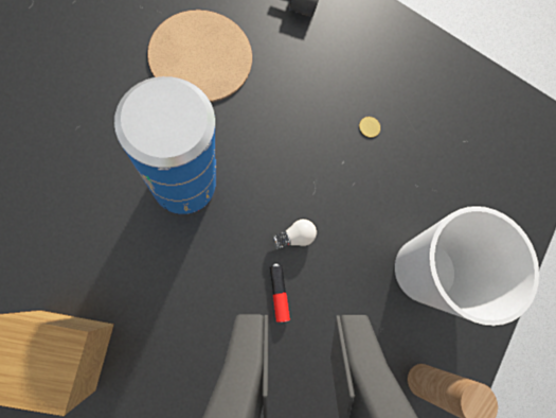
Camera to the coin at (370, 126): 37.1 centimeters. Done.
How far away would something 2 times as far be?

74.2 centimeters

